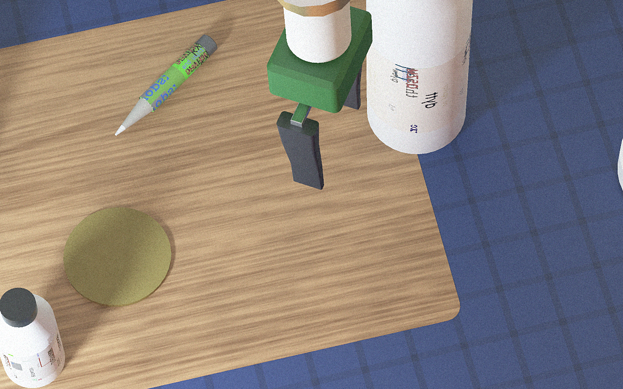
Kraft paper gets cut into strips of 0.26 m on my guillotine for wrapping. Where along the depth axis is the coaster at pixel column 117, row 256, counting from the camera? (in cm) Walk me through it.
Real size ~ 9.3 cm
Endpoints: (63, 256), (171, 256)
Apparent size = 171 - 63 = 108 px
Focal length ~ 2610 px
Depth = focal length * real size / apparent size = 2610 * 9.3 / 108 = 224.8 cm
